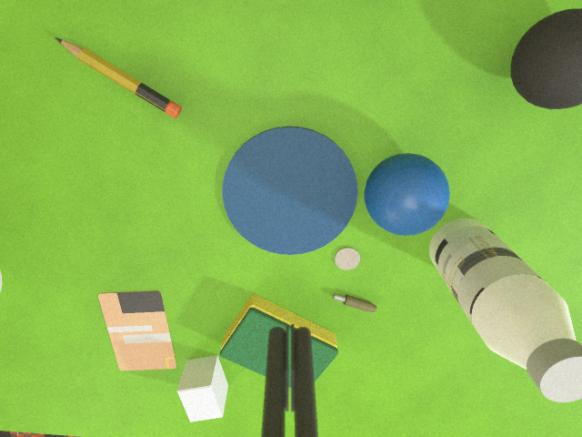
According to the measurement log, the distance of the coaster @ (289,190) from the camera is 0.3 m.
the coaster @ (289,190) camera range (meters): 0.3
